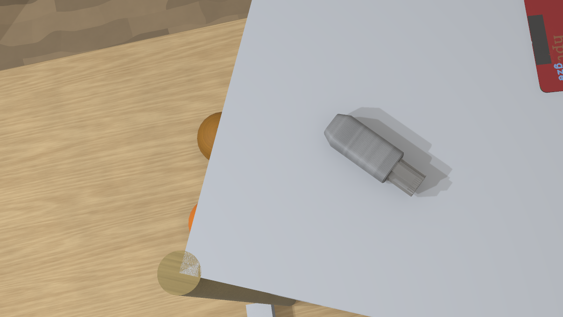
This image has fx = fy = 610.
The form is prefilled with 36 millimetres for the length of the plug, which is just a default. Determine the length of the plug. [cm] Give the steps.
Depth: about 29.5 cm
Endpoints: (330, 123), (419, 186)
Size in pixels = sqrt((419 - 330)^2 + (186 - 123)^2) = 109 px
True size = depth * size in pixels / focal length = 29.5 * 109 / 610 = 5.3 cm
